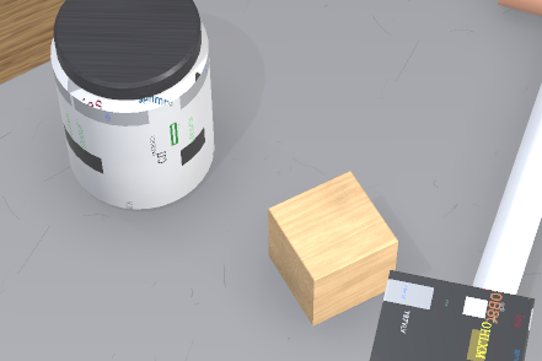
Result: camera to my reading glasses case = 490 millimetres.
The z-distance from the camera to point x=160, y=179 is 1013 millimetres.
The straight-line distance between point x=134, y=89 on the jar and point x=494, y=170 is 242 millimetres.
